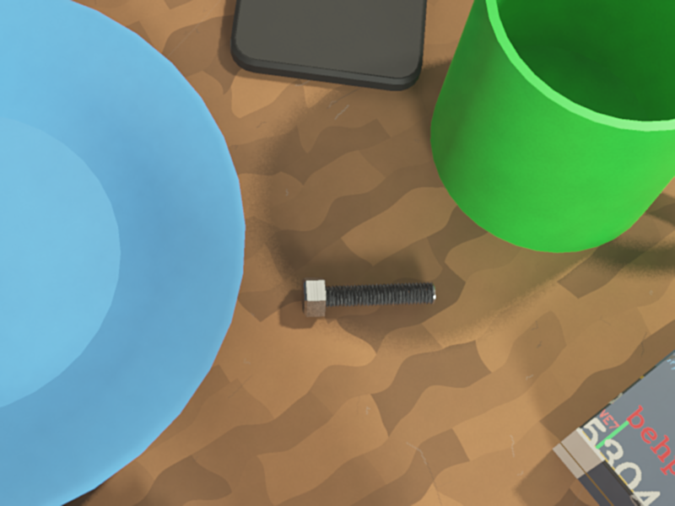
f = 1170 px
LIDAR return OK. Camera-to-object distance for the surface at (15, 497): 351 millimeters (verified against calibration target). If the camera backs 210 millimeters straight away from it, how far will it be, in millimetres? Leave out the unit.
561
